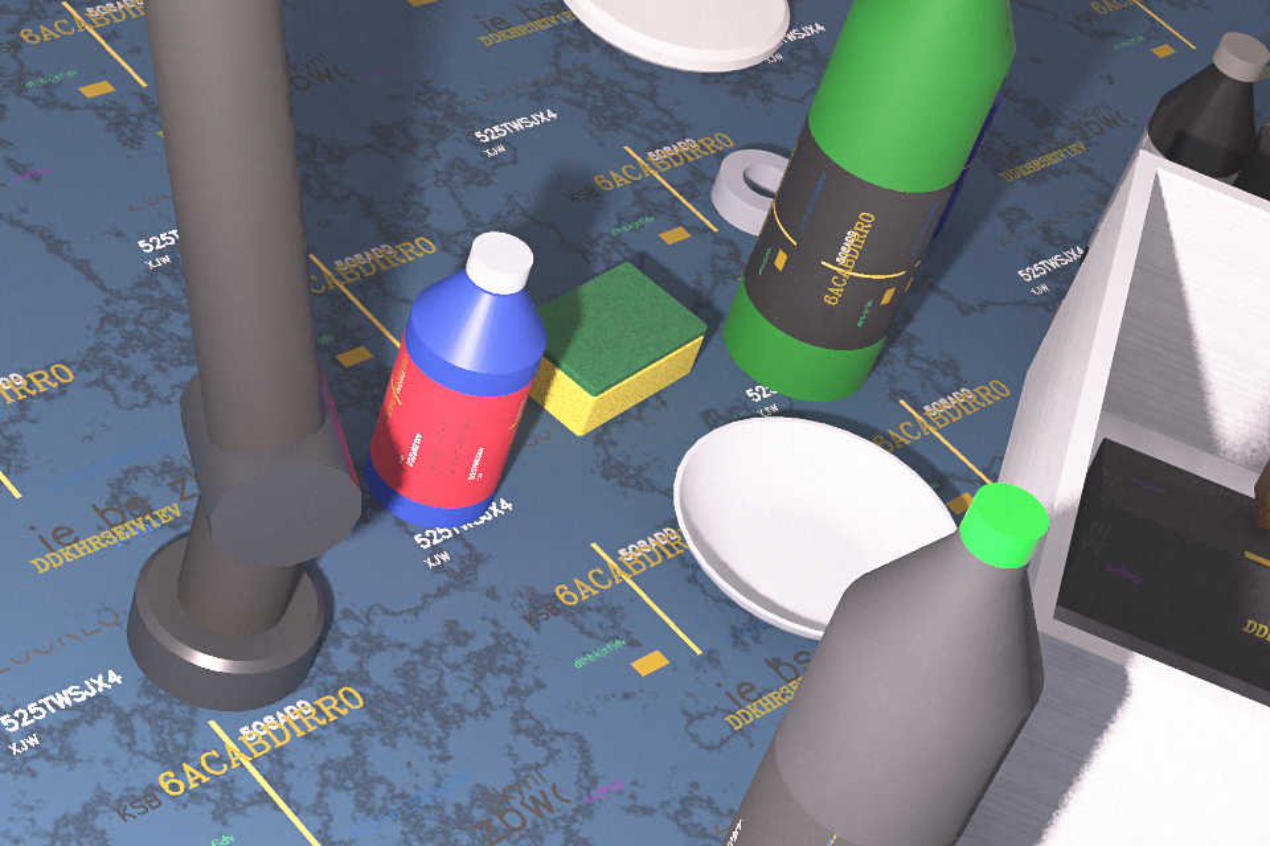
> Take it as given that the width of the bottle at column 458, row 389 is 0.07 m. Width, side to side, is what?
0.07 m.
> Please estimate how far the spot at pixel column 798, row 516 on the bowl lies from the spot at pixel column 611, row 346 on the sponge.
0.14 m.
